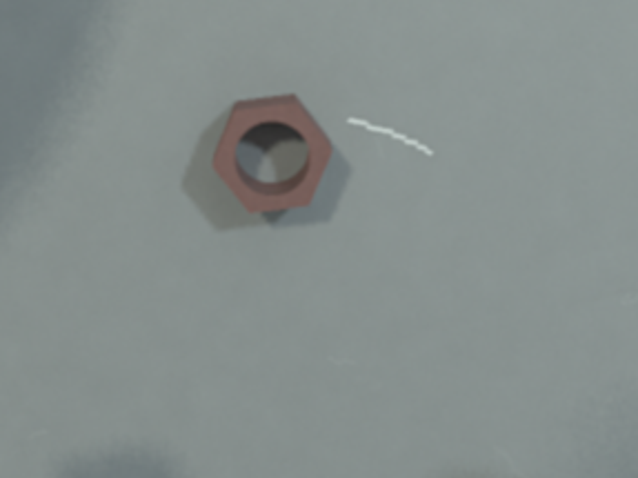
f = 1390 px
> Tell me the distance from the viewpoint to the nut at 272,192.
129 mm
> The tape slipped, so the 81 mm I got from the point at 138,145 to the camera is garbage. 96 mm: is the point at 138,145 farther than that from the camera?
Yes
